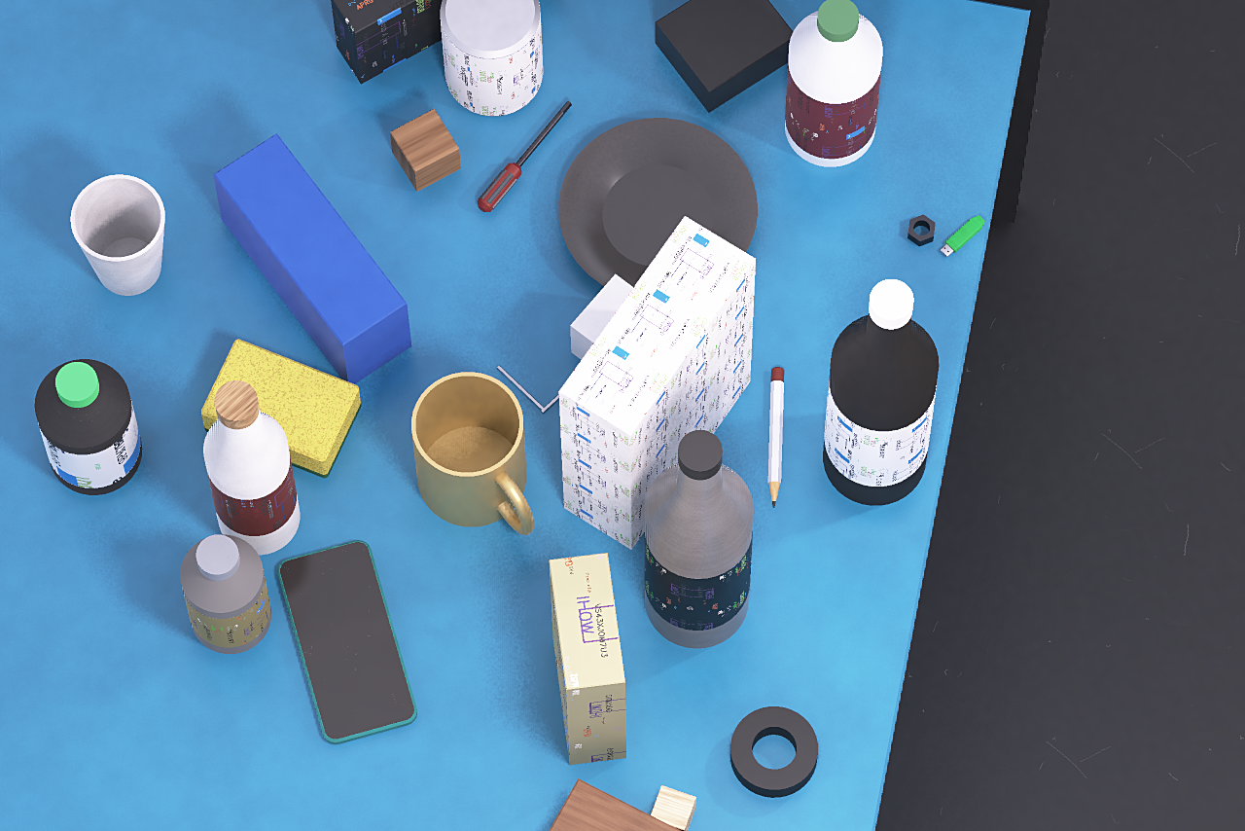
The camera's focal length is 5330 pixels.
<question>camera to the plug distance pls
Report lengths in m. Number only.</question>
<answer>3.97</answer>
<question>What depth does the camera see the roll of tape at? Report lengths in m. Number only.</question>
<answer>3.82</answer>
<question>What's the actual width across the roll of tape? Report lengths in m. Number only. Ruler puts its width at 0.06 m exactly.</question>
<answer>0.06</answer>
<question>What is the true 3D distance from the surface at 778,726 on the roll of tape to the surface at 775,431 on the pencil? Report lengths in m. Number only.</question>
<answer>0.22</answer>
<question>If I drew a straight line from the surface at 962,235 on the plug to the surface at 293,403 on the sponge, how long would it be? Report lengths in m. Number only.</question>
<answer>0.5</answer>
